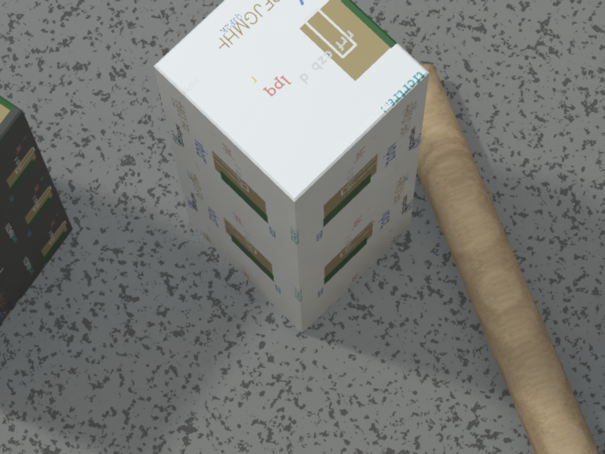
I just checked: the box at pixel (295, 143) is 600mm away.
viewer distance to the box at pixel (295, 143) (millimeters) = 600
